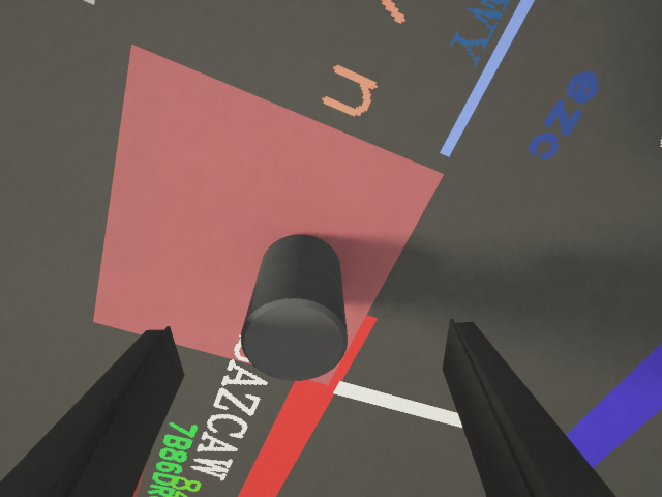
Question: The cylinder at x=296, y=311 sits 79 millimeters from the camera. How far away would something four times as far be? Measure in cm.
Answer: 31.6 centimeters

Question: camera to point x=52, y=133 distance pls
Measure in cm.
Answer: 9.4 centimeters

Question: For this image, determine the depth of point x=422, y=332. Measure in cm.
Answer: 12.7 centimeters

